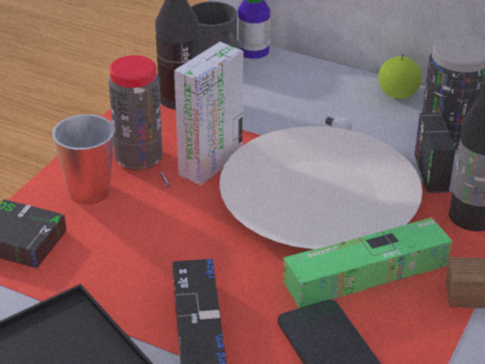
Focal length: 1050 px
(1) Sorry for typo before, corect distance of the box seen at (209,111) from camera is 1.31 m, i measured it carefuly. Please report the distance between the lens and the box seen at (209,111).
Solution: 1.31 m
